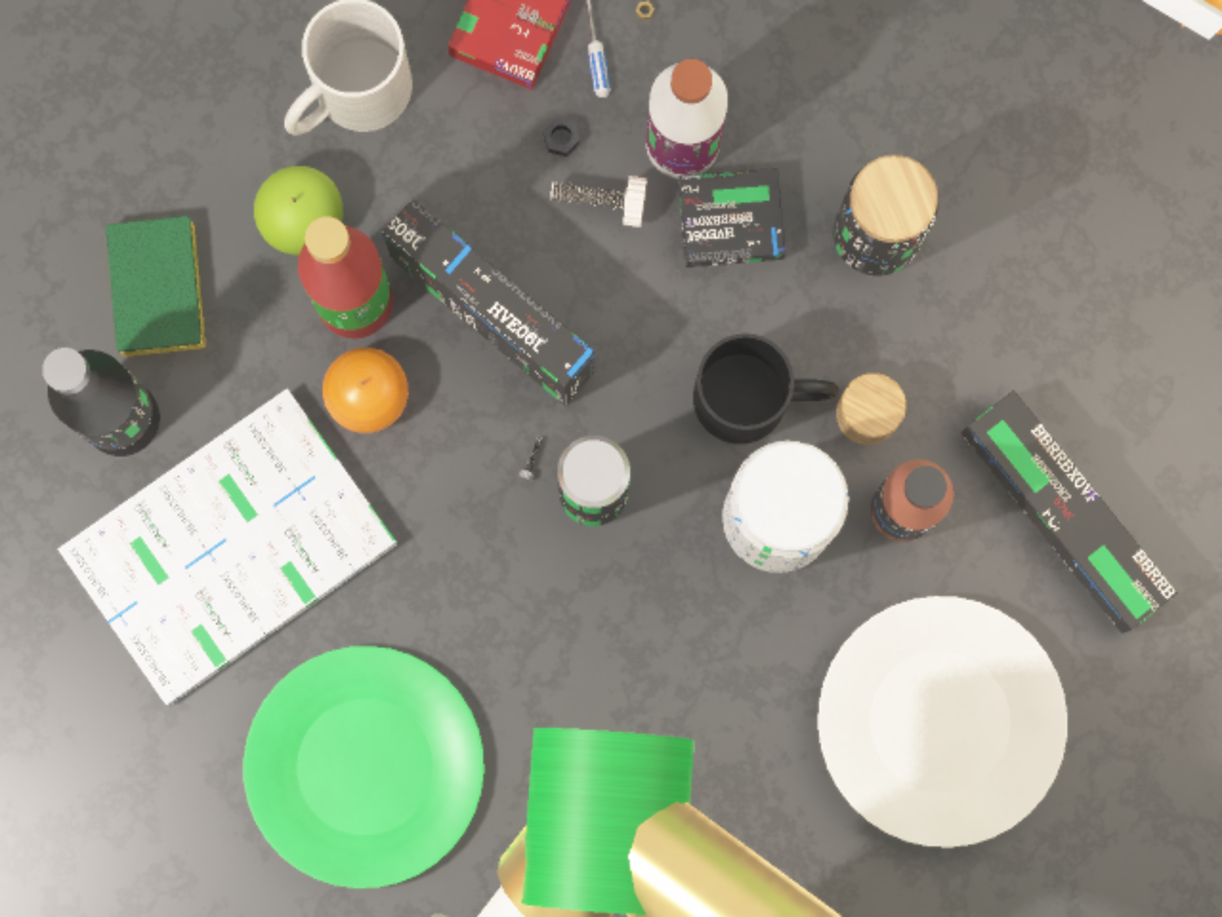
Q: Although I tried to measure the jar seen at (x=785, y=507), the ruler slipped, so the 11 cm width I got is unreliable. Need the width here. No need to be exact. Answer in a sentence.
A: The width of the jar seen at (x=785, y=507) is 8 cm.
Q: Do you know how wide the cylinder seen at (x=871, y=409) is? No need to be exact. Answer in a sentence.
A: The width across the cylinder seen at (x=871, y=409) works out to 5 cm.
